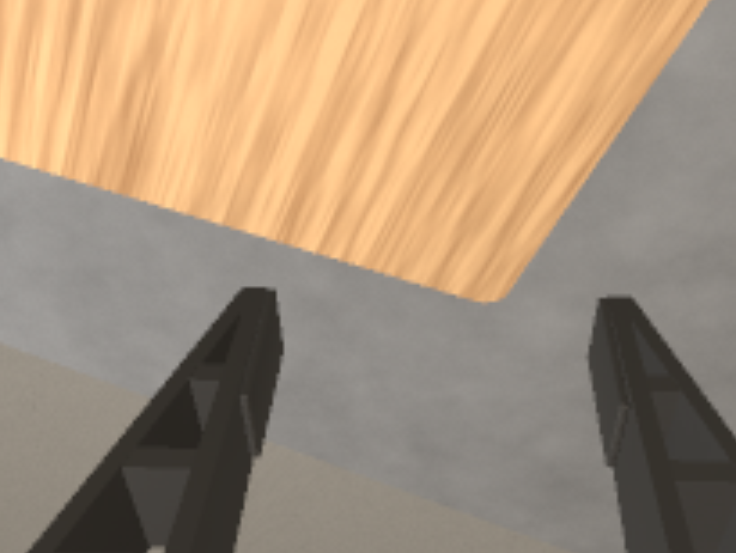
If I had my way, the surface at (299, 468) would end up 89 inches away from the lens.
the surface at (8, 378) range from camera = 63.6 inches.
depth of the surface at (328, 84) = 12.7 inches.
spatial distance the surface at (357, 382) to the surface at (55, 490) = 63.4 inches.
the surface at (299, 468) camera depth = 70.2 inches.
